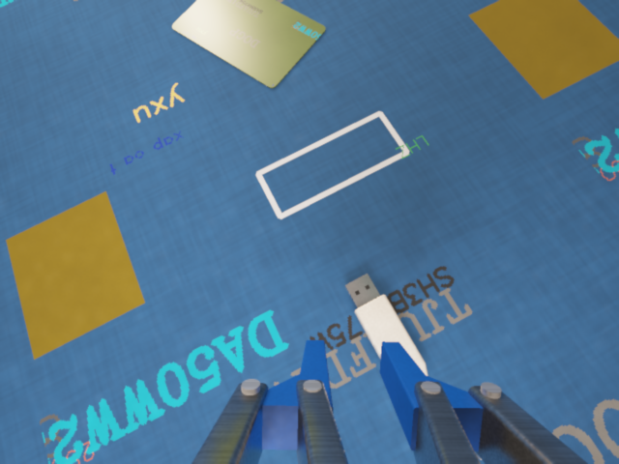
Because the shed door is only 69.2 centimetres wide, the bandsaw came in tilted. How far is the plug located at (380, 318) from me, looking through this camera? Depth: 15.2 centimetres.
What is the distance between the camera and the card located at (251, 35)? 21.4 centimetres.
